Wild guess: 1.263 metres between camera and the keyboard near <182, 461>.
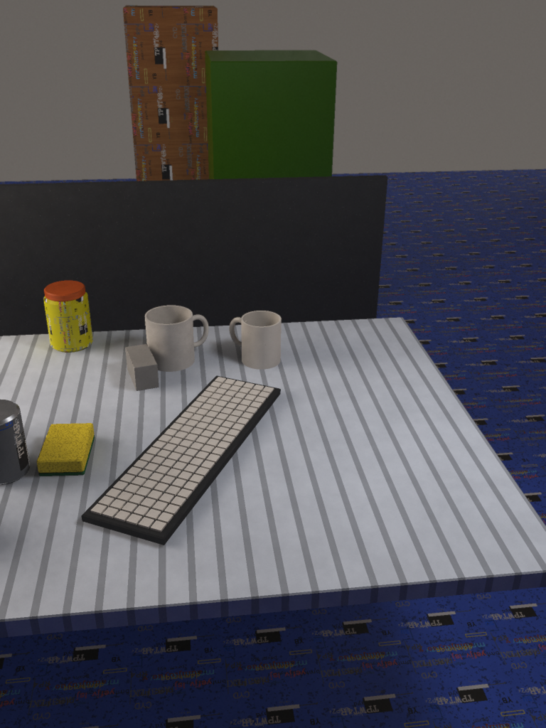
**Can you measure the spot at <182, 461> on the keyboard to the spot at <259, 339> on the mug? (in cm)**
35.1 cm.

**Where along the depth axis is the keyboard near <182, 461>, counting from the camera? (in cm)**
112.9 cm.

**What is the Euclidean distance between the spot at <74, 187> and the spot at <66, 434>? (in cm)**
72.3 cm.

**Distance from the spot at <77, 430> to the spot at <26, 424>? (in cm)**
12.4 cm.

